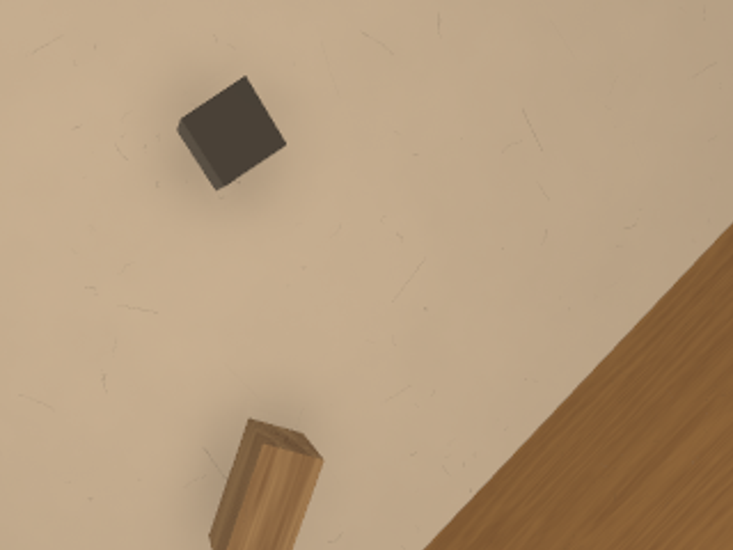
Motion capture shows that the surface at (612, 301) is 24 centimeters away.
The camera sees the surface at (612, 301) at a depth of 24 centimeters.
